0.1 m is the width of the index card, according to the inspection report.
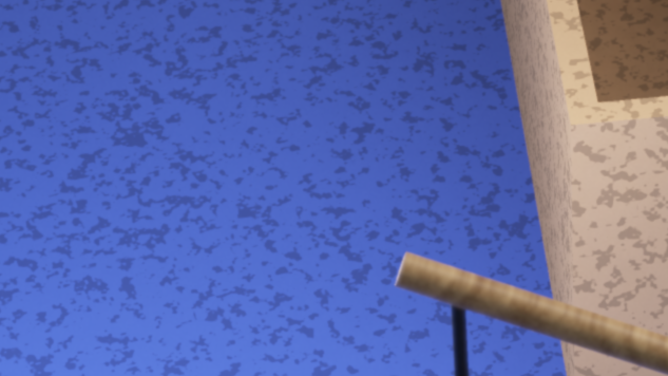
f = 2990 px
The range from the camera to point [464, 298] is 0.416 m.
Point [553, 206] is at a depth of 0.922 m.
